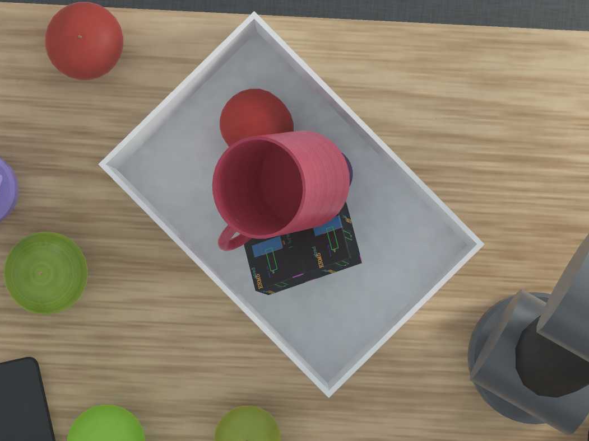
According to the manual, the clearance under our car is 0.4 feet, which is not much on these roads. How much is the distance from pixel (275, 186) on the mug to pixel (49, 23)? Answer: 0.9 feet.
